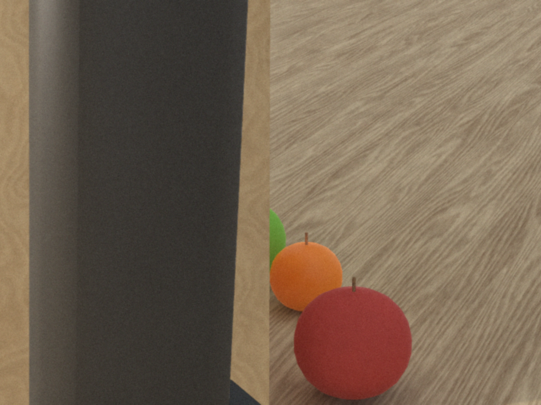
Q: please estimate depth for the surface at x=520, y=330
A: 110.3 centimetres
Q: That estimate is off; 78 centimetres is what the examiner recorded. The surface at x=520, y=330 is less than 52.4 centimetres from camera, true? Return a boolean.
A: false
